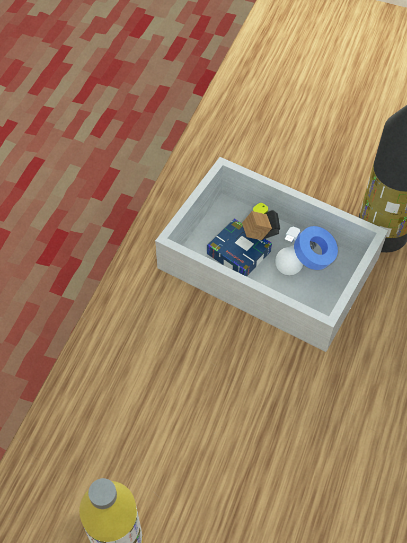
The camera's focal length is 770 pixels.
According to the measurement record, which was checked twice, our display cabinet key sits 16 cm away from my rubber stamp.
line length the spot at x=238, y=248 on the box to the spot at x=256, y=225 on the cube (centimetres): 6
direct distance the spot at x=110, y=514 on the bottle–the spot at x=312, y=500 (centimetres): 31
